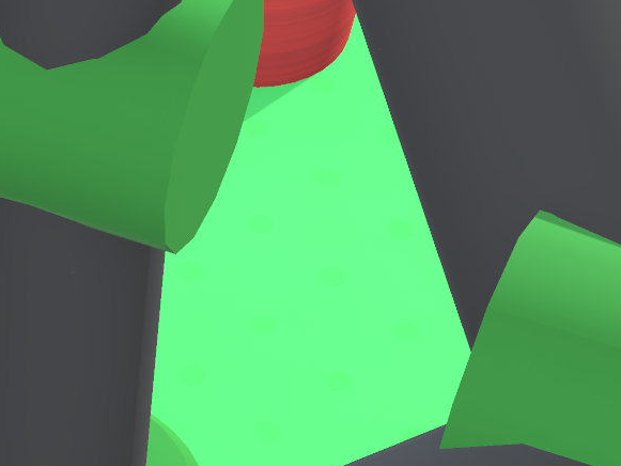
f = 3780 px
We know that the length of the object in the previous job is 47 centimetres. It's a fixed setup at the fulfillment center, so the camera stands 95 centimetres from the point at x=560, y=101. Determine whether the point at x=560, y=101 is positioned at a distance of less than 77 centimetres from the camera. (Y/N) N.
